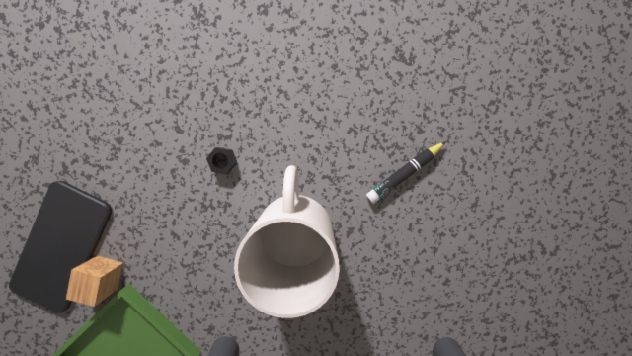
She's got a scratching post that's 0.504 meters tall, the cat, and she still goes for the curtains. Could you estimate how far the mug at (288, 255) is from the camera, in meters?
0.34
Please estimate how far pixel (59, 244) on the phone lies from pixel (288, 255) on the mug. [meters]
0.251
